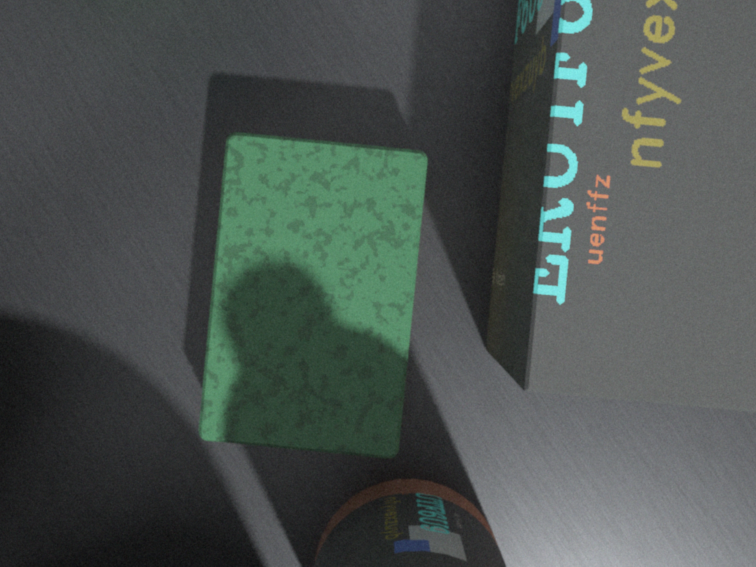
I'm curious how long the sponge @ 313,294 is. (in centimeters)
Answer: 8.9
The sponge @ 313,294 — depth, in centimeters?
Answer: 24.3
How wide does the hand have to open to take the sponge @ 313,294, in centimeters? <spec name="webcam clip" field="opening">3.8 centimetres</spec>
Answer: 5.8
